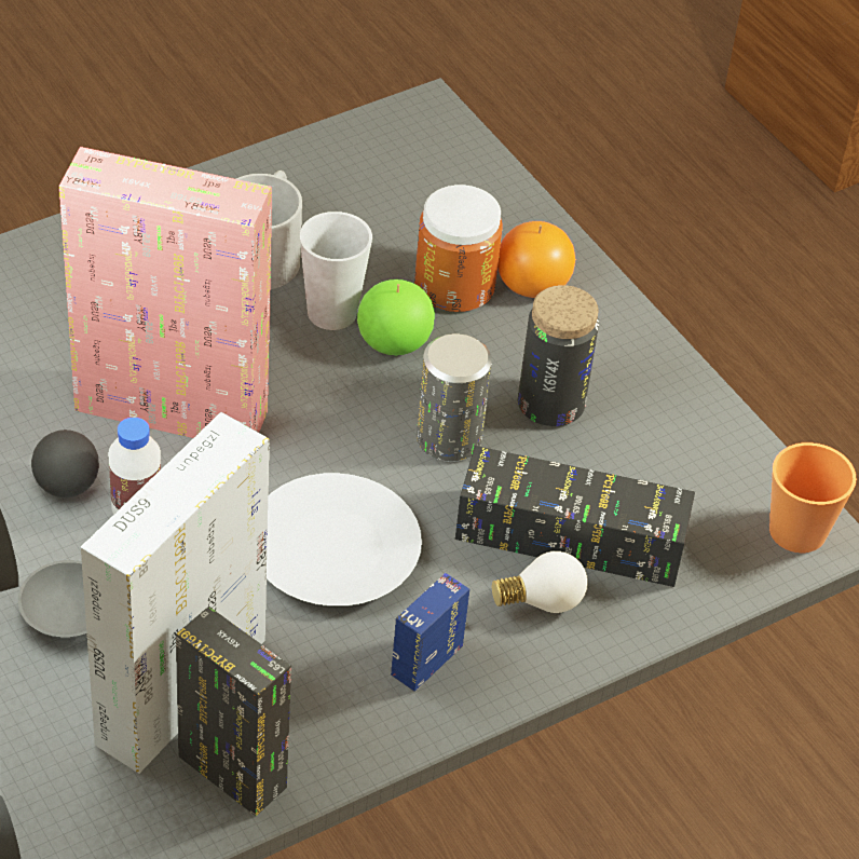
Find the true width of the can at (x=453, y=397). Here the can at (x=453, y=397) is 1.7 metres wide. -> 1.7 metres can't be right. It looks like about 0.06 metres.
